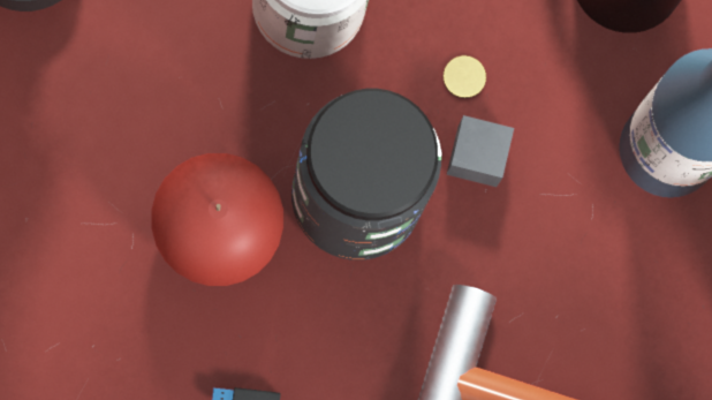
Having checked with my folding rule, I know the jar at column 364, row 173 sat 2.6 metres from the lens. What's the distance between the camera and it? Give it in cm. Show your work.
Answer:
Depth ≈ 260.0 cm, as given
Answer: 260.0 cm
